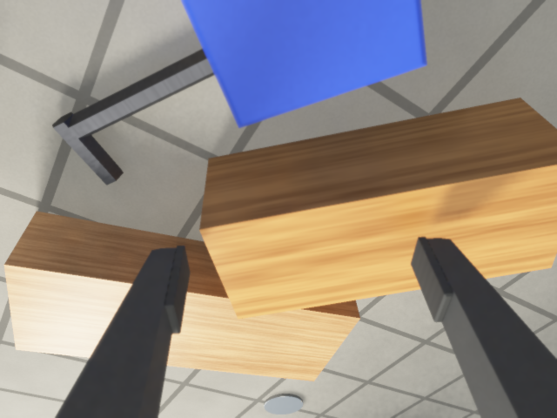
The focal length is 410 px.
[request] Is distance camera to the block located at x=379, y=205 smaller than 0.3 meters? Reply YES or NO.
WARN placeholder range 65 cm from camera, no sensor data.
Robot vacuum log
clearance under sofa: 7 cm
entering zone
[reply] YES.
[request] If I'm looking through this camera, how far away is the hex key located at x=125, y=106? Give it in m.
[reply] 0.119 meters.
